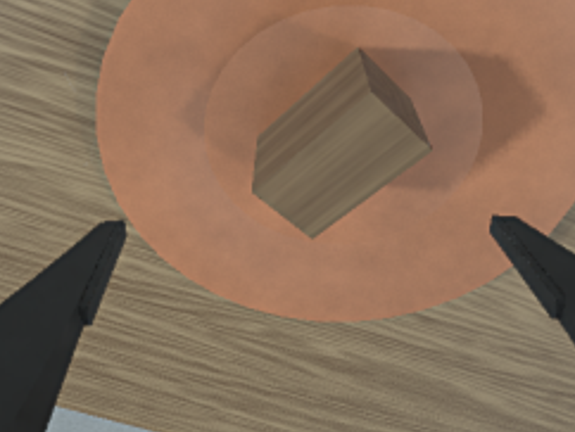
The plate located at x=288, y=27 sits 25 centimeters from the camera.
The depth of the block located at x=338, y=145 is 24 centimeters.
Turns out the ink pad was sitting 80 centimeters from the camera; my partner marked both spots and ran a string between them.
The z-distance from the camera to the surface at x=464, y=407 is 46 centimeters.
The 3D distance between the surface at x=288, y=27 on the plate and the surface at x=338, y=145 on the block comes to 7 centimeters.
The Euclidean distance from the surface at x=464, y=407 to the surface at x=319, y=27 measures 34 centimeters.
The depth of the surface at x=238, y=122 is 29 centimeters.
